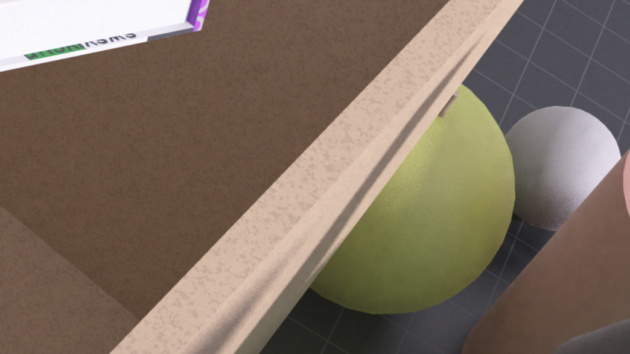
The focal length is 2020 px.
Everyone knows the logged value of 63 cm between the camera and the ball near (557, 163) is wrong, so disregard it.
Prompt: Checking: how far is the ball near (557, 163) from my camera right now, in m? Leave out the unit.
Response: 0.67

